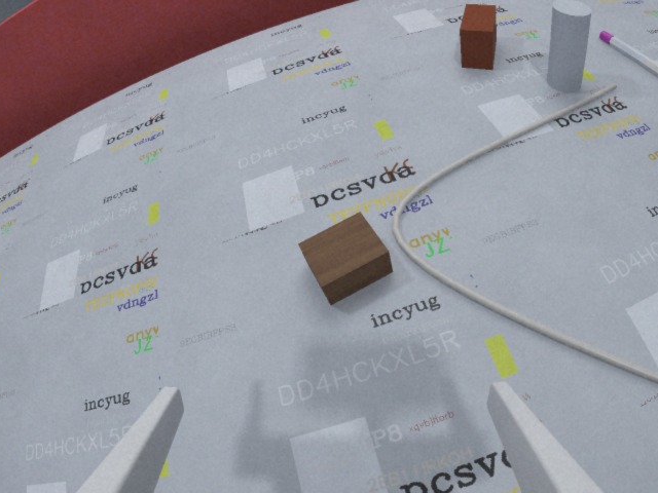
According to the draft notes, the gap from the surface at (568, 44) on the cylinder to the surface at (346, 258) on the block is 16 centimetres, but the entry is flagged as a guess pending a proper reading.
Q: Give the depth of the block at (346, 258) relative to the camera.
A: 23 centimetres
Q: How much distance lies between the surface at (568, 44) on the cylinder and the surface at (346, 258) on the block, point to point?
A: 23 centimetres
